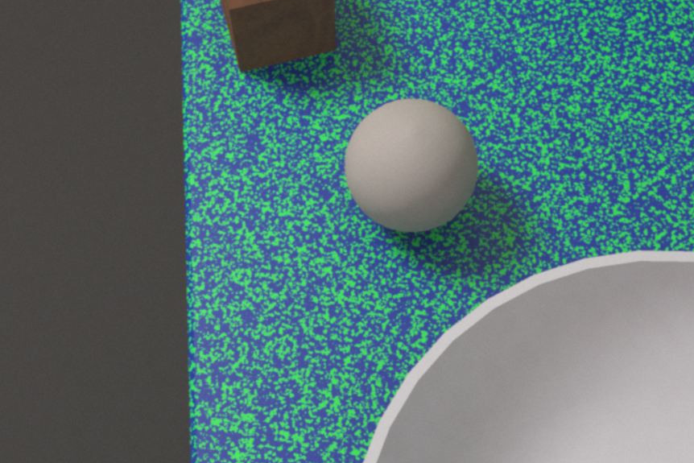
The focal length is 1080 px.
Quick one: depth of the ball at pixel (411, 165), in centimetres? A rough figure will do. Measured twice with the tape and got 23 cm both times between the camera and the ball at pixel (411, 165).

23

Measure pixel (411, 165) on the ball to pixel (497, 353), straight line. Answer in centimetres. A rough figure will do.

4

